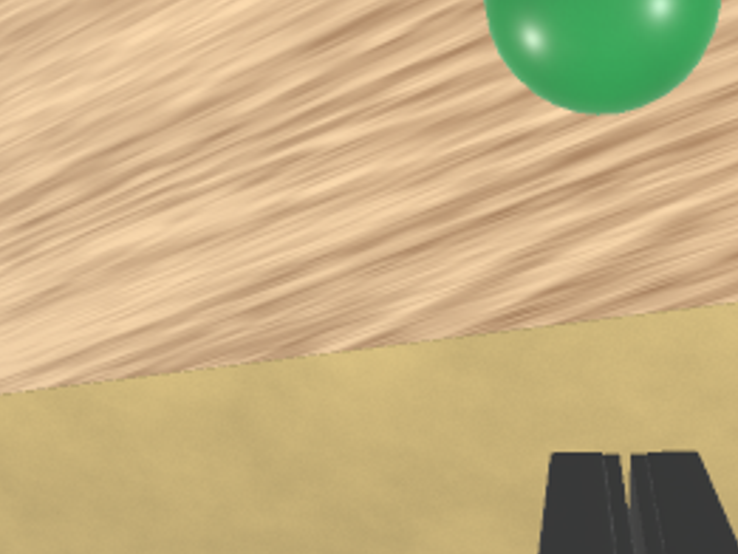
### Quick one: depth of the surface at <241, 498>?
About 34.8 cm.

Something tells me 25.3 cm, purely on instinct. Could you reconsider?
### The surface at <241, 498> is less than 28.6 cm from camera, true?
No.

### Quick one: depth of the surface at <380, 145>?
About 25 cm.

